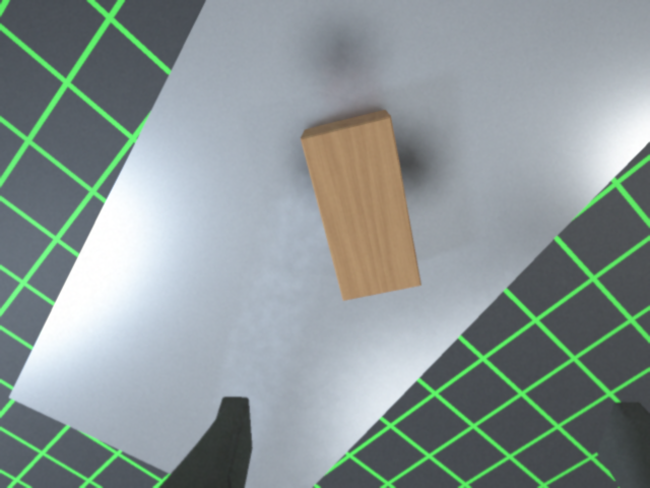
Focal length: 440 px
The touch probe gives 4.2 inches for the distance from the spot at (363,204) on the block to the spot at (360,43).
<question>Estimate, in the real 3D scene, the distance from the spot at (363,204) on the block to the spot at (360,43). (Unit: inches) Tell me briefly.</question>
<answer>It comes to 4.2 inches.</answer>
